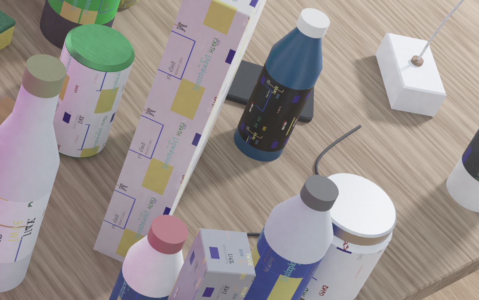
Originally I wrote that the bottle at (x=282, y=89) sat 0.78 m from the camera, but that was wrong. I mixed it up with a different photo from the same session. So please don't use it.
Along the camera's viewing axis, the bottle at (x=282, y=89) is 1.148 m out.
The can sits 1.064 m from the camera.
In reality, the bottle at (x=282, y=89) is 0.054 m wide.
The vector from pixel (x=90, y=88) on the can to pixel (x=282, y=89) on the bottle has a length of 0.199 m.
